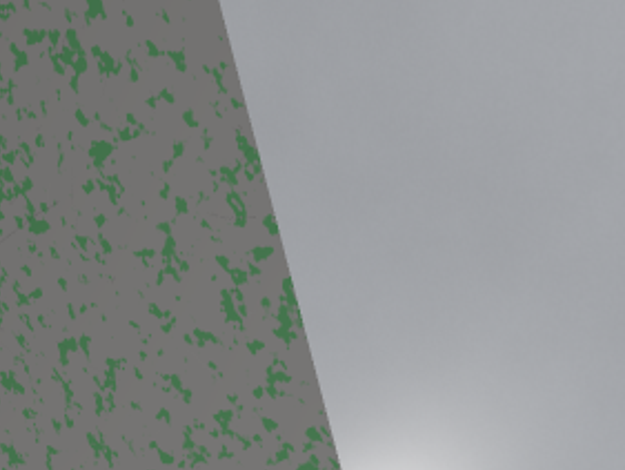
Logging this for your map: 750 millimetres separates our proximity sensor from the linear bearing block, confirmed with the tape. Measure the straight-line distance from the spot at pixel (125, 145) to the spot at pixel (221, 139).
~43 millimetres
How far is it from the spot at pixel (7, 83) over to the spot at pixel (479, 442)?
~247 millimetres
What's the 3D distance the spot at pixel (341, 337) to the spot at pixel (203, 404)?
~162 millimetres
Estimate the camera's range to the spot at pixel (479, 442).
~162 millimetres
